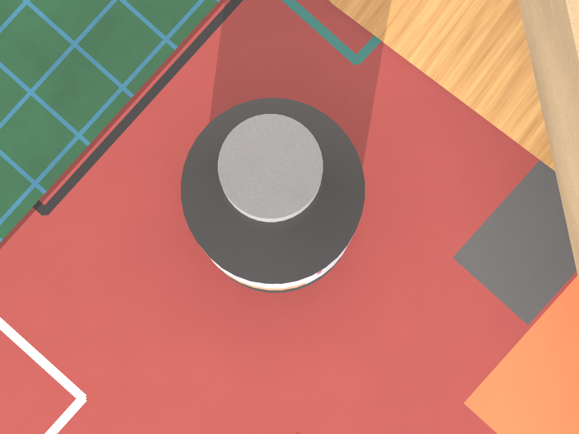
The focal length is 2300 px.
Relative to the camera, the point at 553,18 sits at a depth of 80.6 cm.
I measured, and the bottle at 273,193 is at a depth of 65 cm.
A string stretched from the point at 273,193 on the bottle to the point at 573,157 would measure 20.3 cm.
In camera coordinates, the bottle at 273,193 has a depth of 65 cm.
